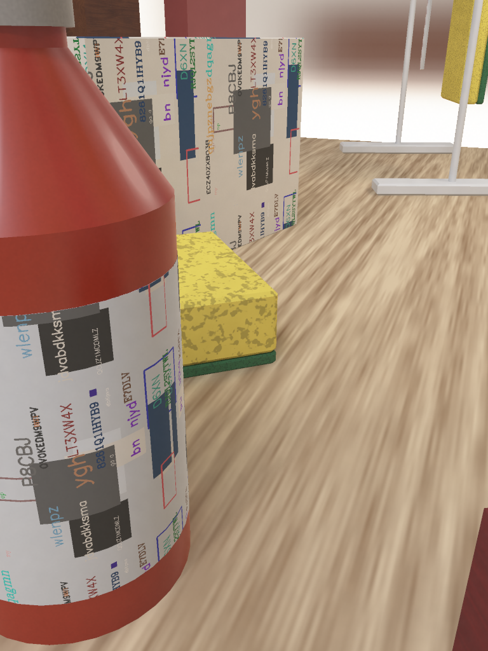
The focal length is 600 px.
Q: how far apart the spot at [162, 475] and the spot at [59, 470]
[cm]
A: 3cm
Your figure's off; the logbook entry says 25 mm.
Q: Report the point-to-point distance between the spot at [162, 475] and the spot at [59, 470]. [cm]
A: 2.5cm
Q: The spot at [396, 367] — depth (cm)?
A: 24.6cm
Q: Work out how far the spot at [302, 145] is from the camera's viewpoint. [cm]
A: 75.7cm
